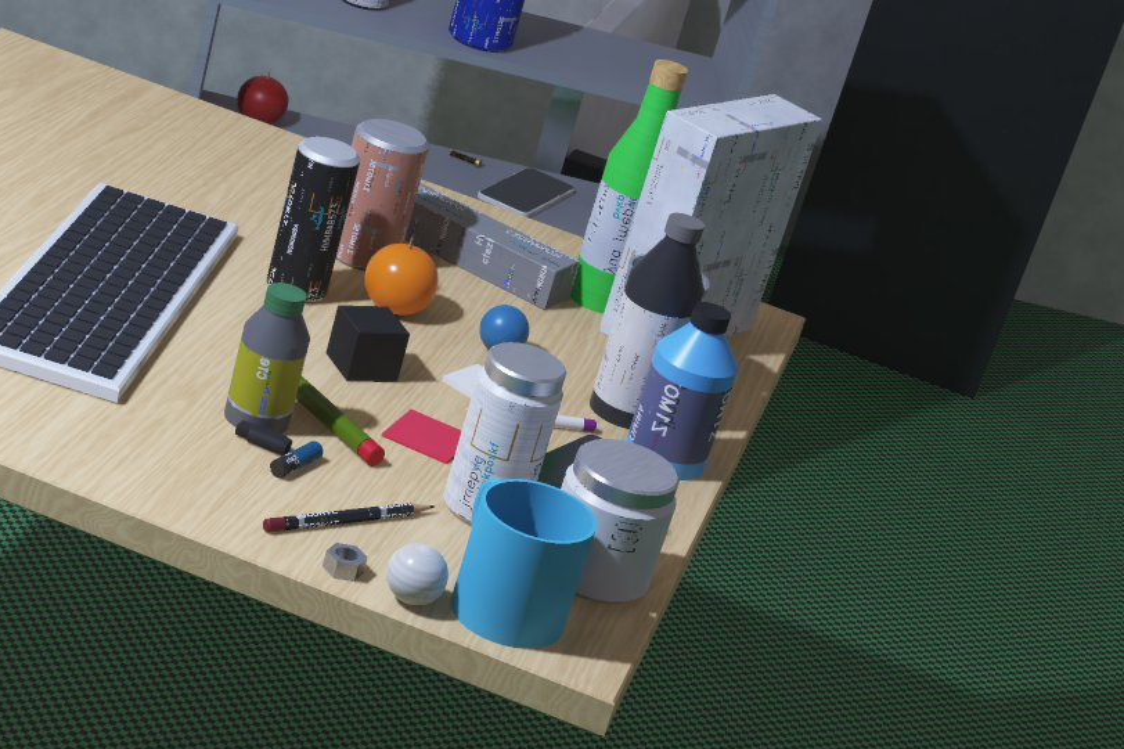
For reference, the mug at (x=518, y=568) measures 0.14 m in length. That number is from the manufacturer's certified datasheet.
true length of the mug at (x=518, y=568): 0.14 m
